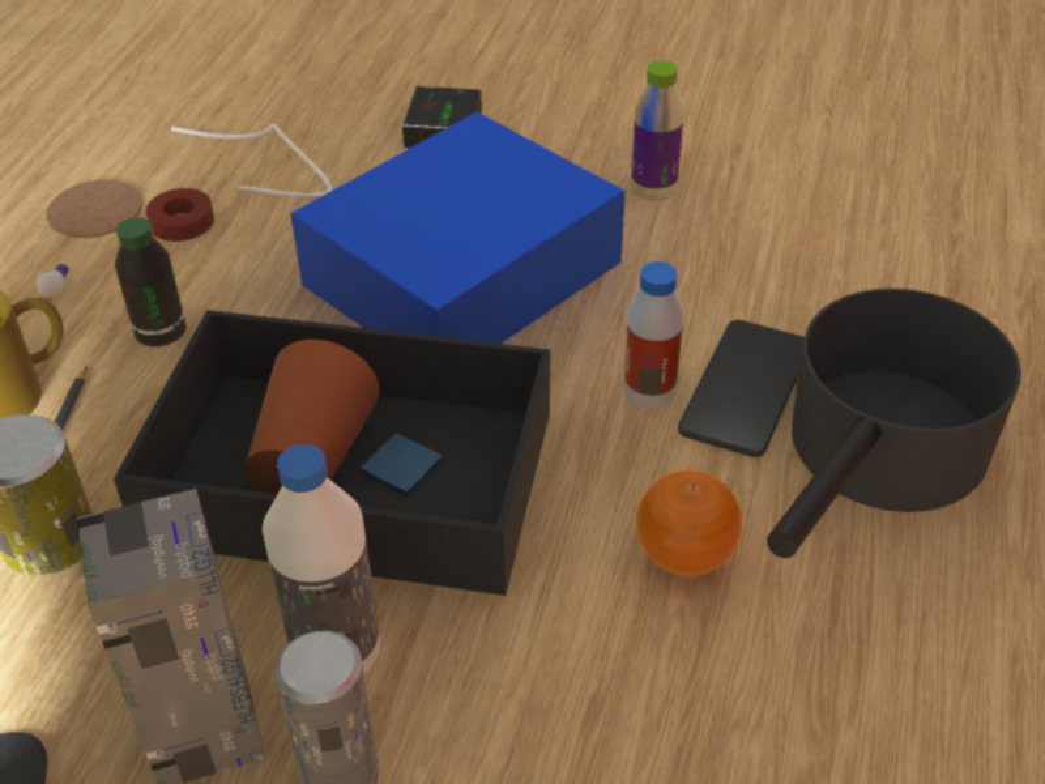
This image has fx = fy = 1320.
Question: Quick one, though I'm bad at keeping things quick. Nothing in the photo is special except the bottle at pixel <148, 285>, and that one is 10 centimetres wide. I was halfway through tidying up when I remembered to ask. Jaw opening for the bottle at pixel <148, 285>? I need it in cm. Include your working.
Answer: True size ≈ 10.0 cm, as given
Answer: 10.0 cm
